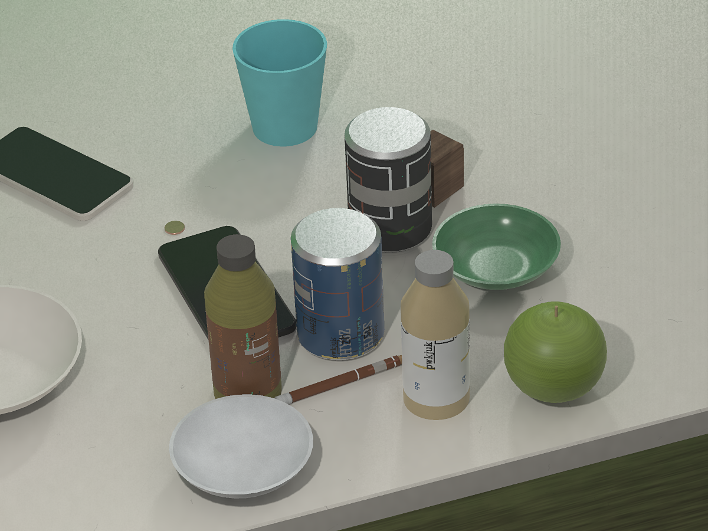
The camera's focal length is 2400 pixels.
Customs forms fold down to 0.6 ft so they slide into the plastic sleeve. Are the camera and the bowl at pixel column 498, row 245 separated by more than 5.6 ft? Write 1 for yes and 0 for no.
1

